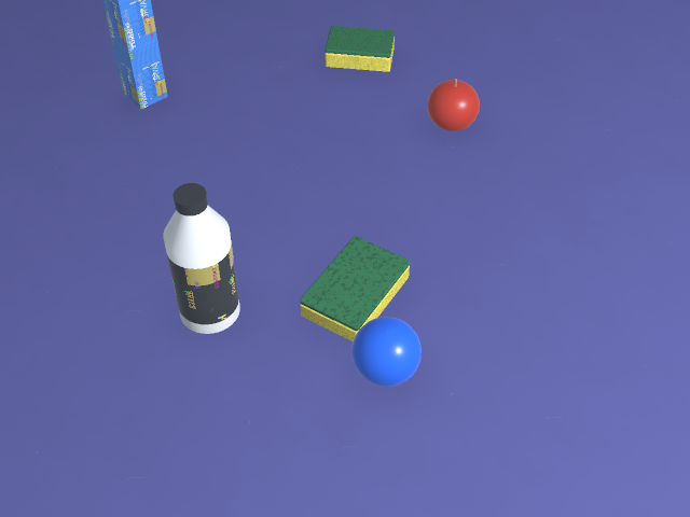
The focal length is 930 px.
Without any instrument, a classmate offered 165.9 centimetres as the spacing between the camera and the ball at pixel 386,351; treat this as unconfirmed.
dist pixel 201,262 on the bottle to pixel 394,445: 24.7 centimetres
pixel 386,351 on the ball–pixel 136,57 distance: 52.2 centimetres
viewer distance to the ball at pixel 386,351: 86.1 centimetres
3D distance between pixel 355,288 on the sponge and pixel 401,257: 6.4 centimetres
